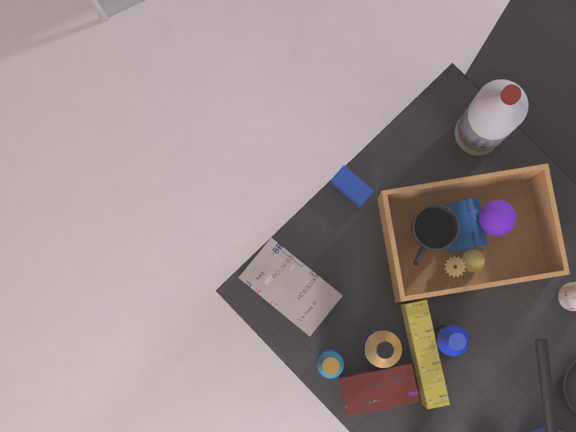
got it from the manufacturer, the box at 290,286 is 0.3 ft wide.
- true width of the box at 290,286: 0.3 ft
